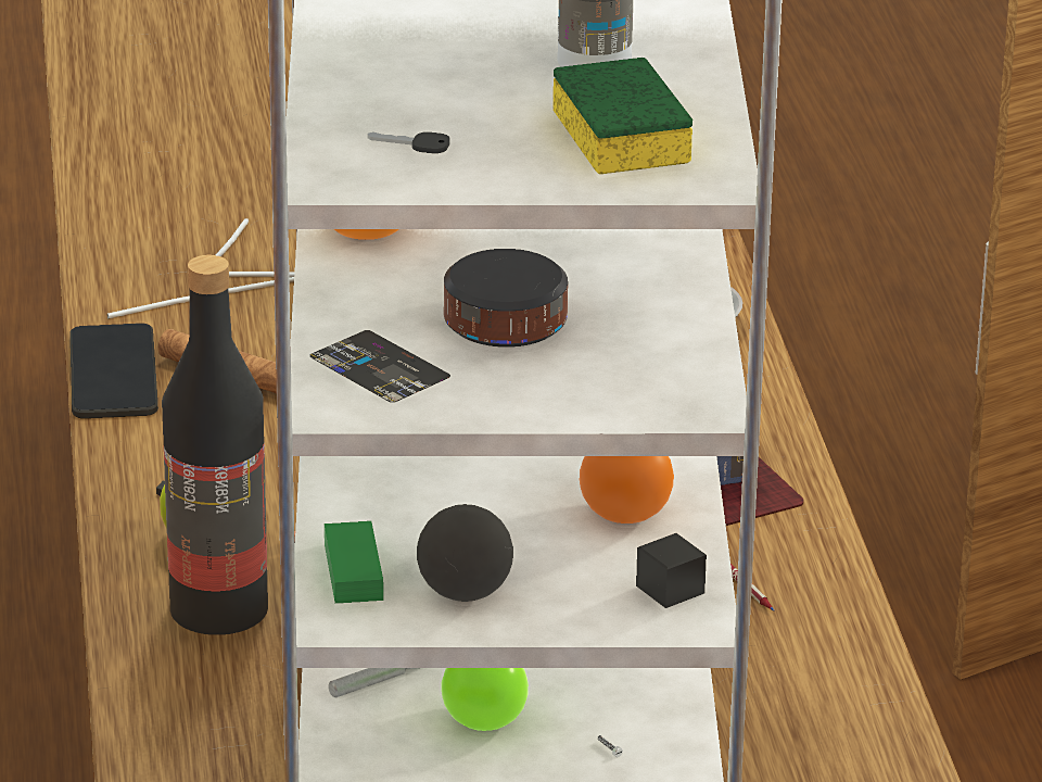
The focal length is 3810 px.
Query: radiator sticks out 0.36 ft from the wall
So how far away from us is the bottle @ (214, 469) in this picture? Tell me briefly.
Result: About 9.3 ft from the camera.
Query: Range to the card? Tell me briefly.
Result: Looks like 8.4 ft.
